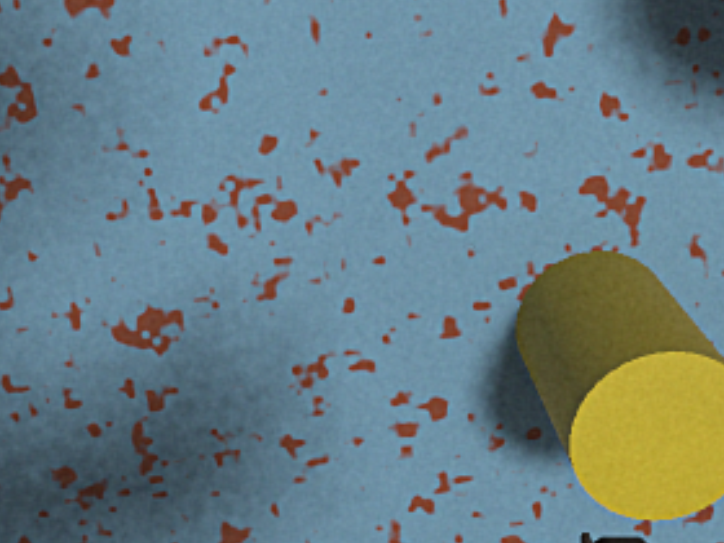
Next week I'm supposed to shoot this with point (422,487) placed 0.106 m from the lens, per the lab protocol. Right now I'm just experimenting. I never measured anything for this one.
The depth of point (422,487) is 0.359 m.
